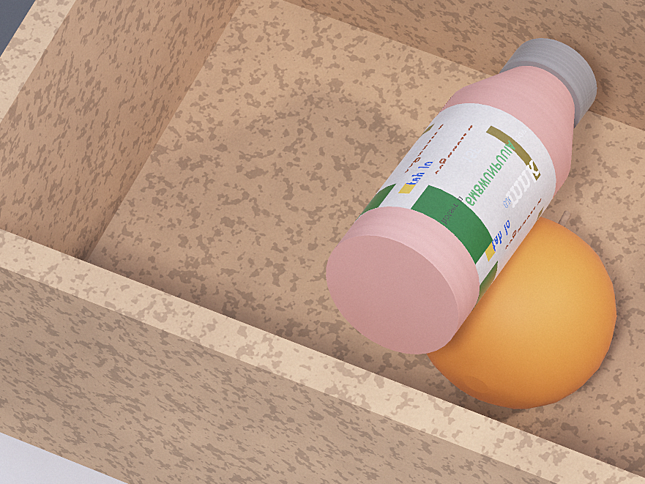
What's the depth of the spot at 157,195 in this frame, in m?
1.49
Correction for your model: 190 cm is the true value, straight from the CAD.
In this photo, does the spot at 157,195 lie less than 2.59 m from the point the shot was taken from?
yep
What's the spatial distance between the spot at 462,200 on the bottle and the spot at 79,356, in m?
0.17
